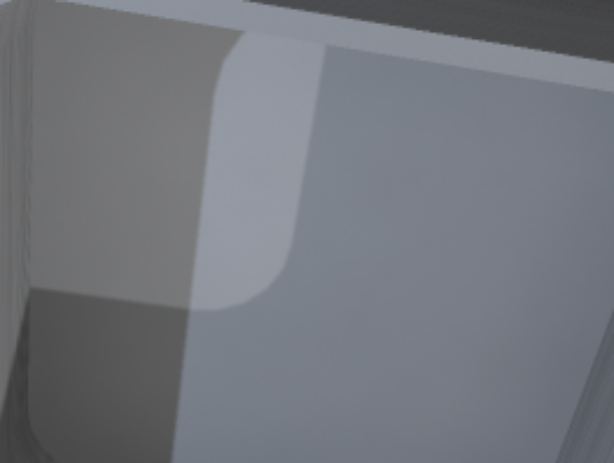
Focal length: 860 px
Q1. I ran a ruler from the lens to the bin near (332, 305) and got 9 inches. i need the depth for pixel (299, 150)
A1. 8 inches

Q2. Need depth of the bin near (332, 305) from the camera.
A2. 9 inches

